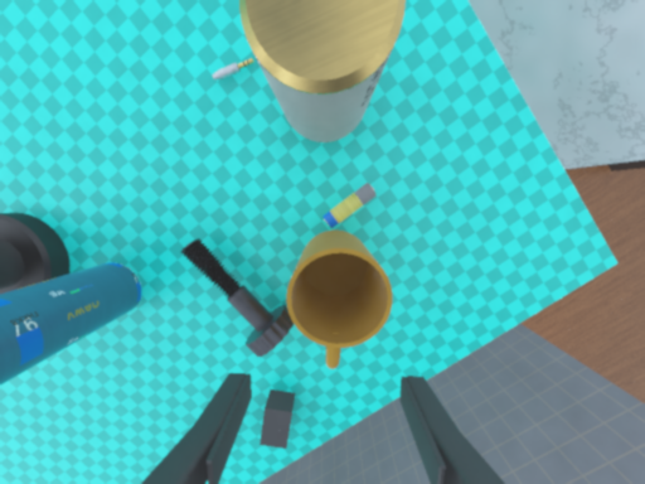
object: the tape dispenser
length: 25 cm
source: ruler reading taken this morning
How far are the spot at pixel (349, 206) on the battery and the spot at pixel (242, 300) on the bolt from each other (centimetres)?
12.5 cm
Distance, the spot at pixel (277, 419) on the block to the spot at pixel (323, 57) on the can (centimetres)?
29.5 cm
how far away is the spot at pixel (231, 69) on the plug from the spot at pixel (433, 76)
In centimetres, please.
17.2 cm
